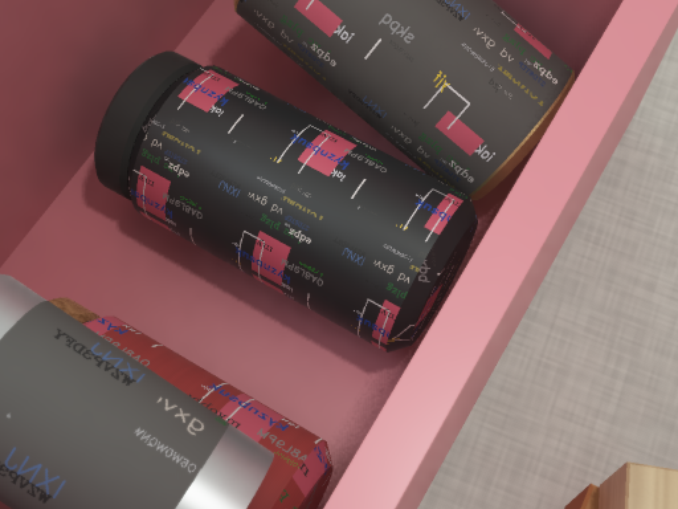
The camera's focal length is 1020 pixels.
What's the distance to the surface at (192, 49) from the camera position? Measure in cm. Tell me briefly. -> 45 centimeters, roughly.
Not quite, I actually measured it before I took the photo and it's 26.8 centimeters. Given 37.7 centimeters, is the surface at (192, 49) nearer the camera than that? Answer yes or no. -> yes
